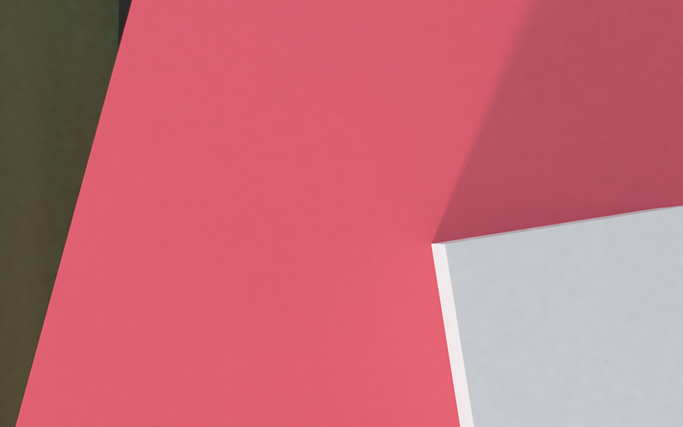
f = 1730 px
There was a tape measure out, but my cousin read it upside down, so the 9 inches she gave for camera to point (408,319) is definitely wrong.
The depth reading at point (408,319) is 14 inches.
